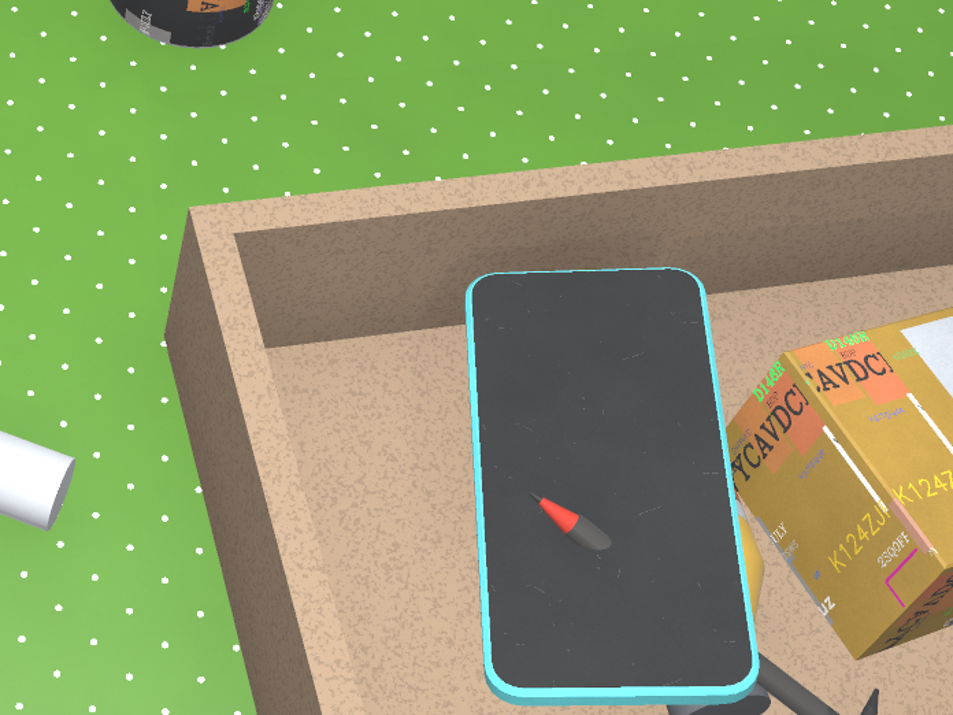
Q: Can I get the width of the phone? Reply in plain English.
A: The span of the phone from edge to edge is 7.5 centimetres.
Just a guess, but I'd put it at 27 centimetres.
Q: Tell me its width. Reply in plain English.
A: For the phone, the width is 7.5 centimetres.
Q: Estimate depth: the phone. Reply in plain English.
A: The depth of the phone is 63 centimetres.
